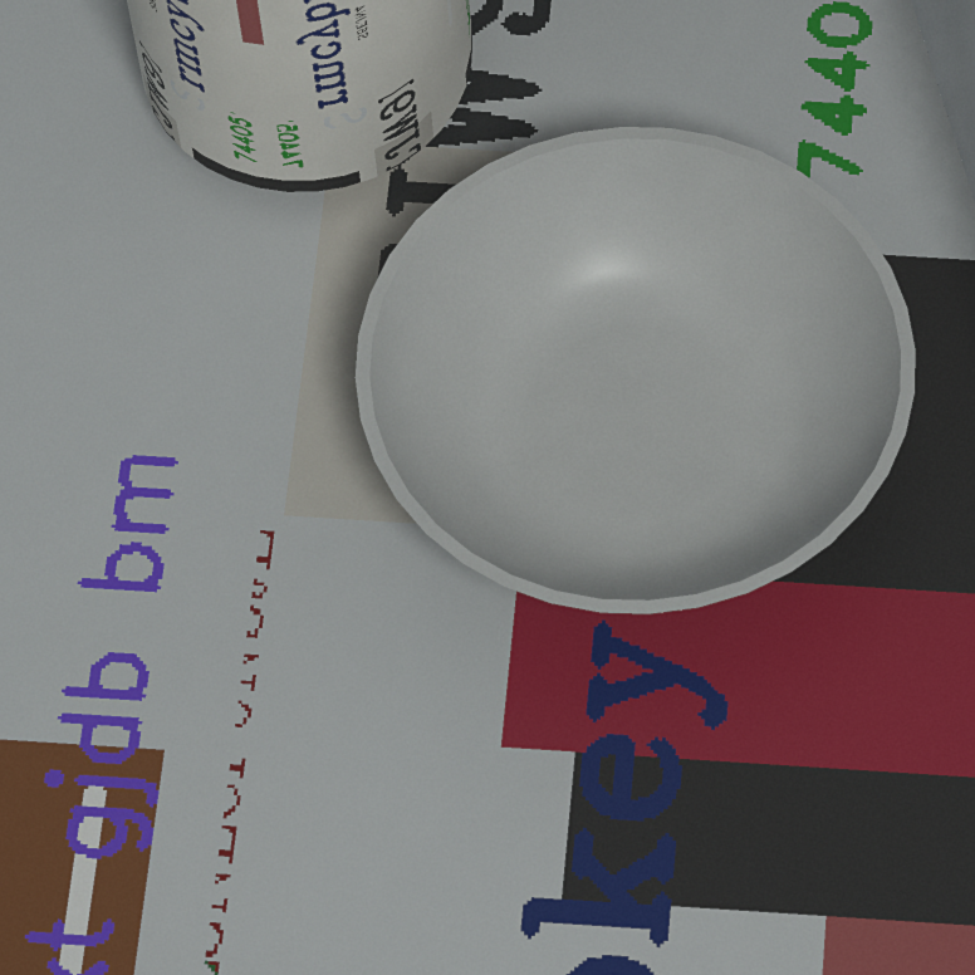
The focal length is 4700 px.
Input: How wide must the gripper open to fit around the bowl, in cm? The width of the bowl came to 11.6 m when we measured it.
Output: About 11.6 centimetres, going by the photo. Is 11.6 m a typo?
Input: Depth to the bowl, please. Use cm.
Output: 100.5 centimetres.
